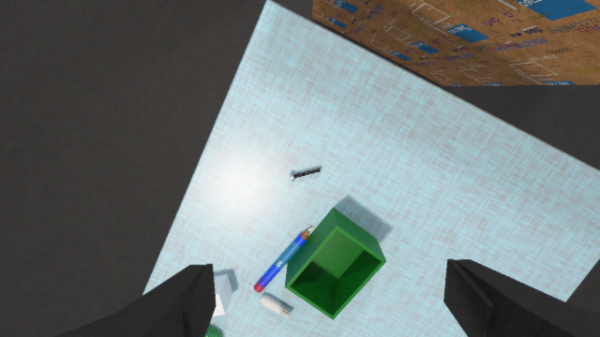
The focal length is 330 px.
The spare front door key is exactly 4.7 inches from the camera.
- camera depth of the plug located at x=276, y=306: 17.9 inches
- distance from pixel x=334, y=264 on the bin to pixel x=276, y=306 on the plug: 3.9 inches
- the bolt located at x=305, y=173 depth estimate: 16.3 inches
